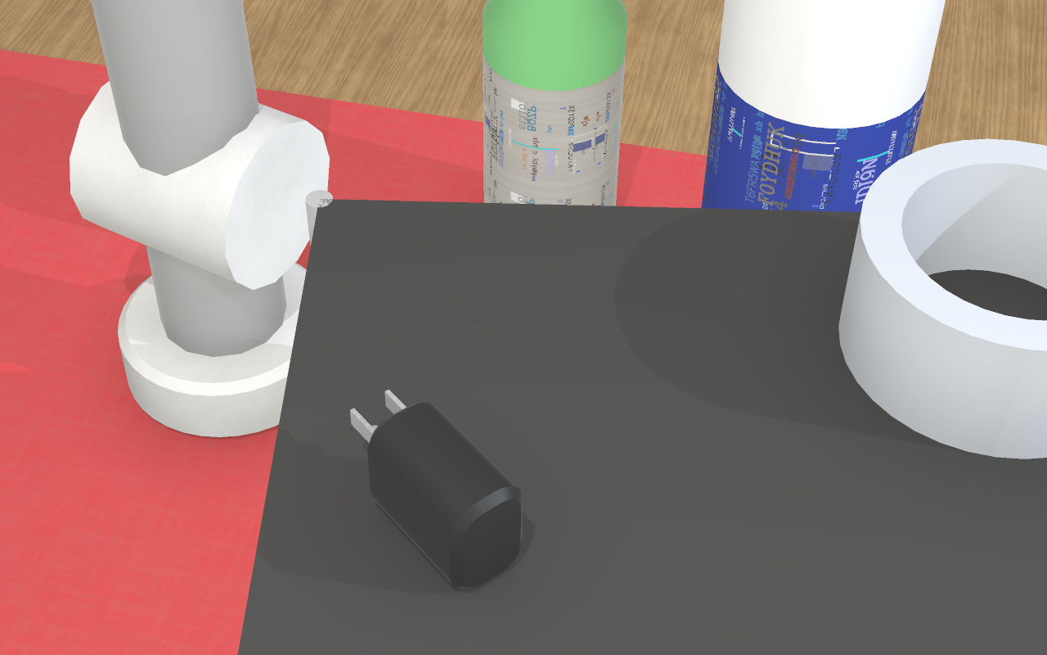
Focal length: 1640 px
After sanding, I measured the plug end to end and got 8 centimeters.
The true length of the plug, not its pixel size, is 8 centimeters.
